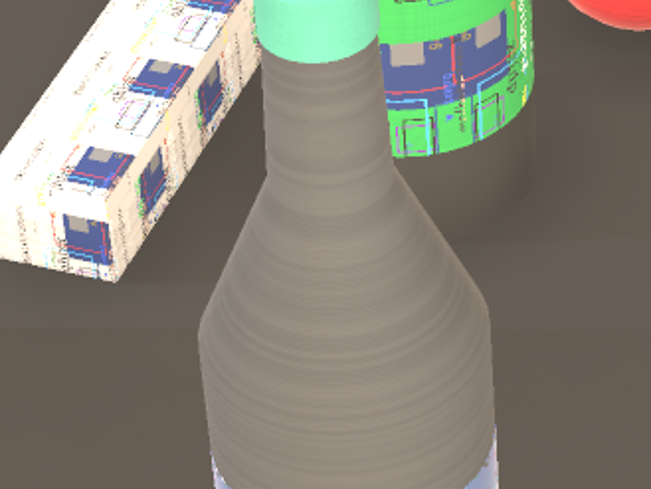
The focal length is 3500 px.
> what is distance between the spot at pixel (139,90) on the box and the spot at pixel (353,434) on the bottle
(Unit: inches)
approx 14.9in
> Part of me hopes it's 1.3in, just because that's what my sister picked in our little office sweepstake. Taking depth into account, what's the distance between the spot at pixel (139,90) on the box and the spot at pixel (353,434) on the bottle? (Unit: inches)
Approximately 14.9in.
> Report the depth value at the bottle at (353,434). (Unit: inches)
Around 34.7in.
